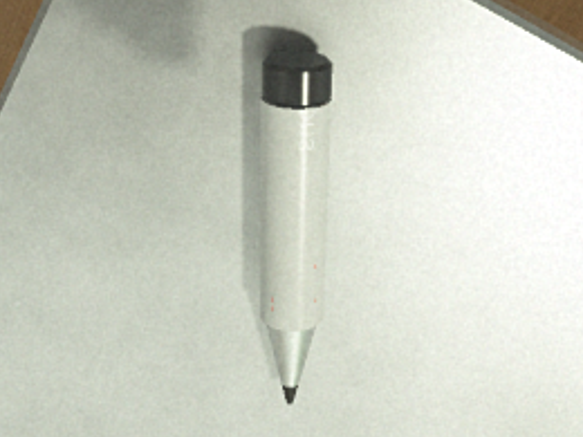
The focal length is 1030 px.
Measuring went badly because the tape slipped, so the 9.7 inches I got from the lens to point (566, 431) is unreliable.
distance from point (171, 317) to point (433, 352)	2.8 inches
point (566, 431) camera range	11.4 inches
